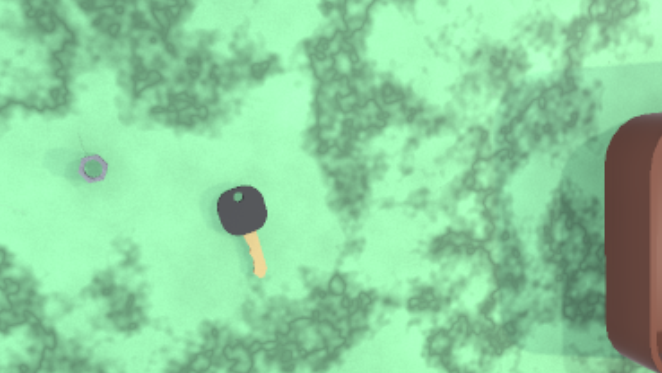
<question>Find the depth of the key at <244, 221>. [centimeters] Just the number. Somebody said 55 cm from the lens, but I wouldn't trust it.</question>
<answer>25.7</answer>
